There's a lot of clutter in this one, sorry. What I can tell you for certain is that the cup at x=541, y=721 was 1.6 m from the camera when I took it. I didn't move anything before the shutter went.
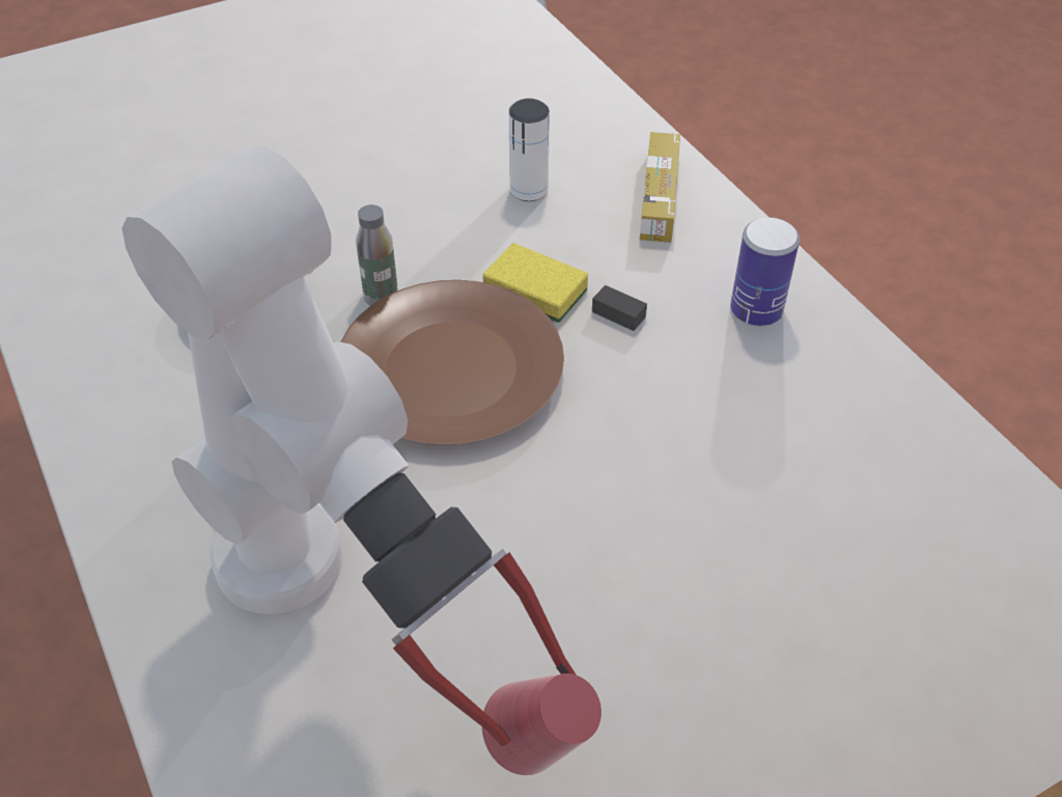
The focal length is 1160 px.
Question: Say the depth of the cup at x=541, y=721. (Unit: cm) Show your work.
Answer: Depth = 160.0 cm (given)
So the depth is 160.0 cm.
